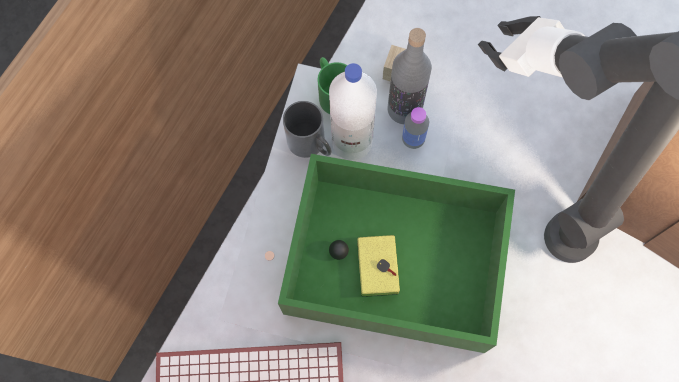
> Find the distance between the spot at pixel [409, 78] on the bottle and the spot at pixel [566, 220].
0.4 meters
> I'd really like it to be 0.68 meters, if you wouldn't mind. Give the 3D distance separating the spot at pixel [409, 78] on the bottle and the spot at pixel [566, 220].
0.4 meters
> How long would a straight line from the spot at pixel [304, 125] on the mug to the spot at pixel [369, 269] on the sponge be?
0.35 meters
